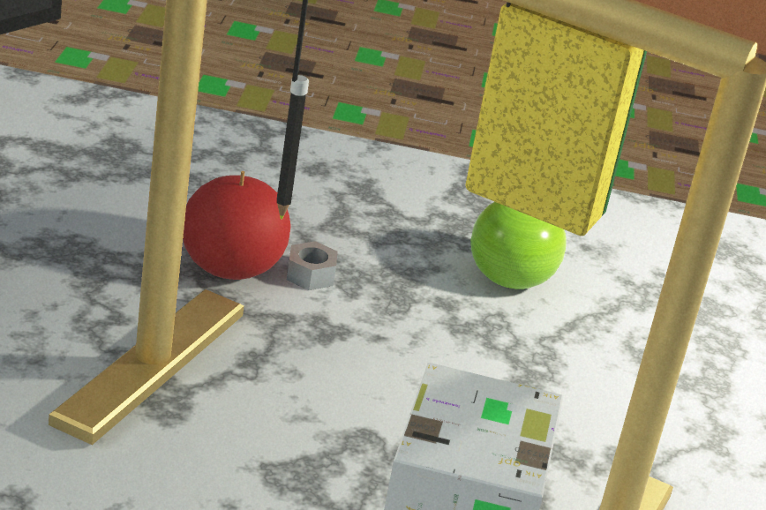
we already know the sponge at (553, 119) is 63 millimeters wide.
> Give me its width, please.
63 millimeters.
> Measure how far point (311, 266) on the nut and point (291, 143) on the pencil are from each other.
Approx. 192 millimeters.
